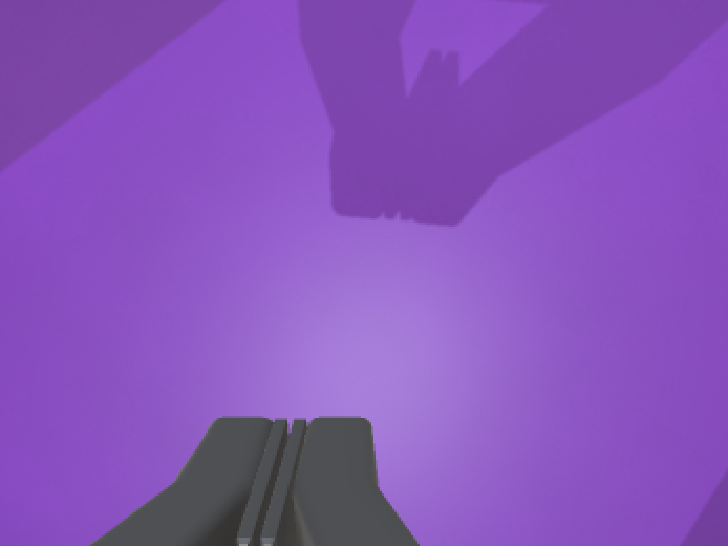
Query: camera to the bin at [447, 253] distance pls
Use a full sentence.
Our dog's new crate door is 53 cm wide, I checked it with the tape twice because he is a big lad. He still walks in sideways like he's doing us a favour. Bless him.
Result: The camera depth at the bin at [447, 253] is 15 cm.
